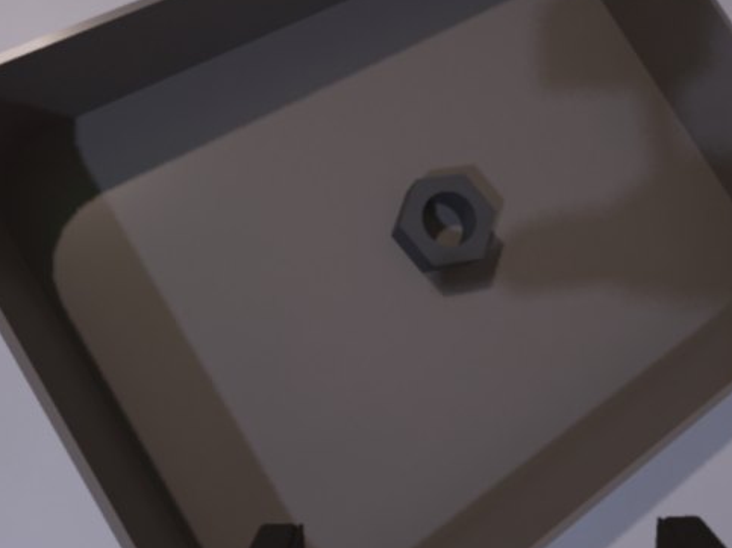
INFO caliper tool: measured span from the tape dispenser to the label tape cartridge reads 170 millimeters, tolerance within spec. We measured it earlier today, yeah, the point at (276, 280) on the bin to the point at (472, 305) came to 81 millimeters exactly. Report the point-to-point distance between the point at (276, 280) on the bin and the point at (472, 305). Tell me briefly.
Straight line: 81 millimeters.
